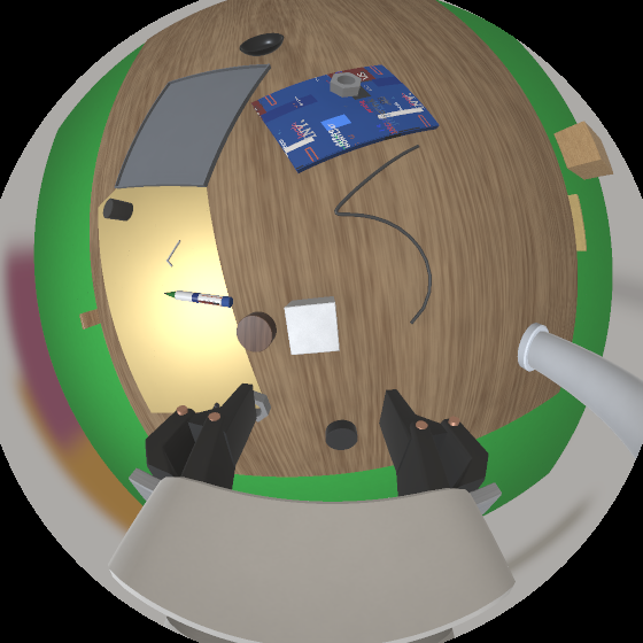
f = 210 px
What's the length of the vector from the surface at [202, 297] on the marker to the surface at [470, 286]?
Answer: roughly 35.9 cm
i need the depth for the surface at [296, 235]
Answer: roughly 23.8 cm
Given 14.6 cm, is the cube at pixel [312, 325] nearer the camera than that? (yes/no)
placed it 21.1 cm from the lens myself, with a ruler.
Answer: no
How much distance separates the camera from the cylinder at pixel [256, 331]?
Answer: roughly 24.2 cm
